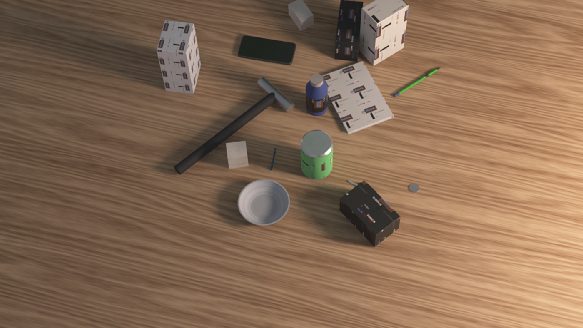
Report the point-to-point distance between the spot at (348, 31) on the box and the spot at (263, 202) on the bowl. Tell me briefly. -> About 0.49 m.
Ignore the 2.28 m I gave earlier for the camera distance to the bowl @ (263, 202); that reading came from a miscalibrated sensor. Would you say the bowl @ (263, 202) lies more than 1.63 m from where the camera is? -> Yes.
